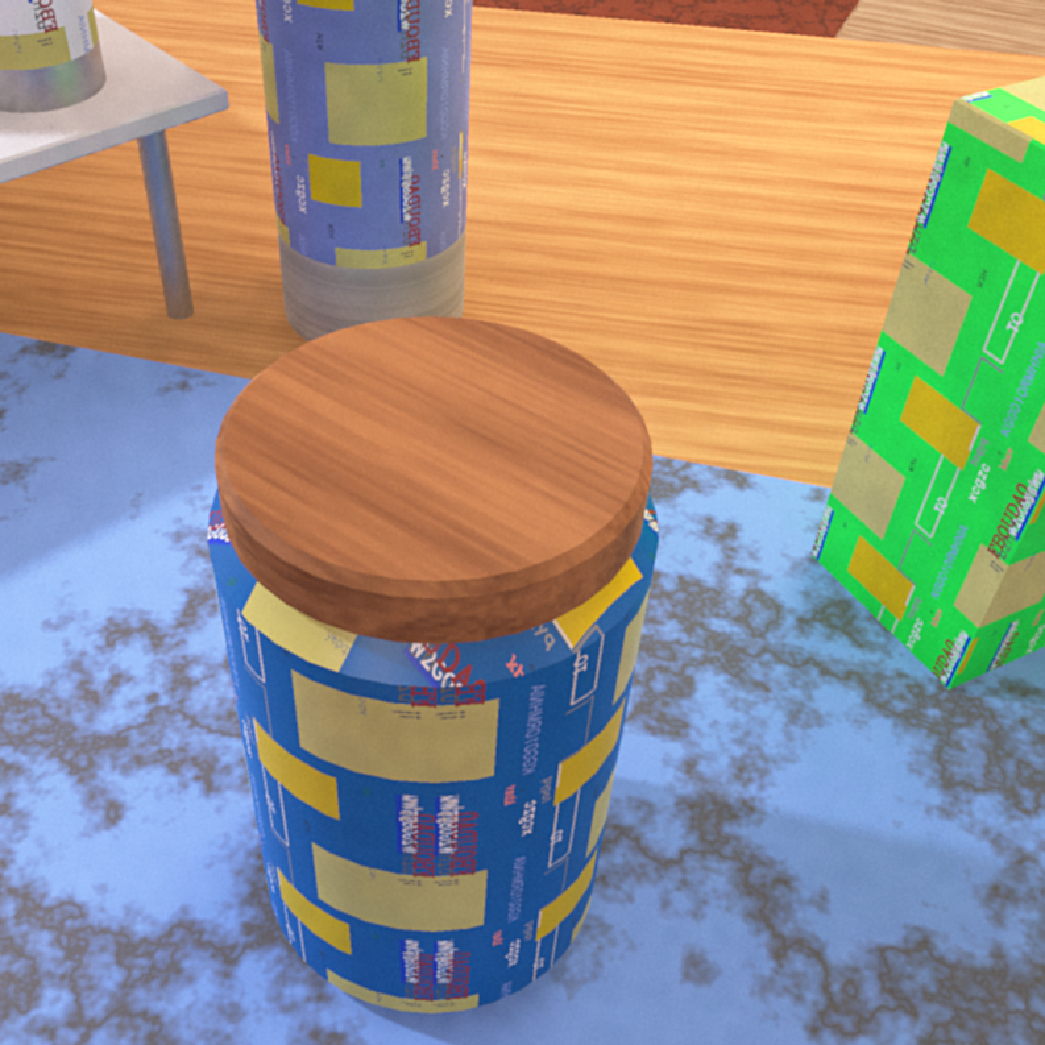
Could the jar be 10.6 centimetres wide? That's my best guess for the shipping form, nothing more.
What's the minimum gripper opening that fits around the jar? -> 7.7 centimetres
